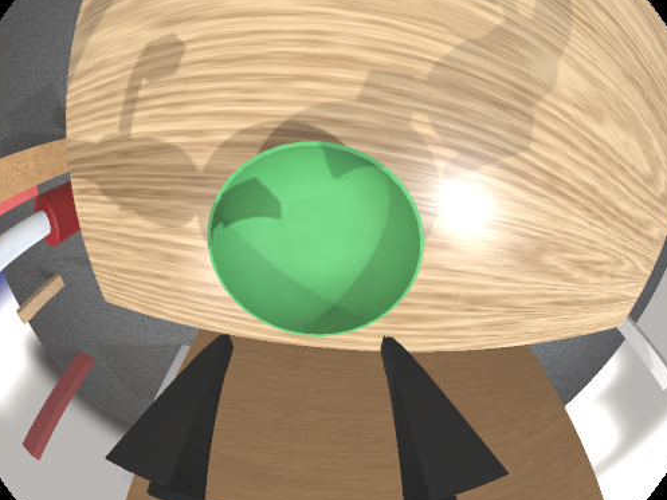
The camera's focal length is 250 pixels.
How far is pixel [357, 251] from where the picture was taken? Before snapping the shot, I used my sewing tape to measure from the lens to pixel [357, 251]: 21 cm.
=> 21 cm.
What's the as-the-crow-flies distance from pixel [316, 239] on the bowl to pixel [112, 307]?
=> Roughly 163.6 cm.
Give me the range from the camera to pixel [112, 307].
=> Roughly 108 cm.
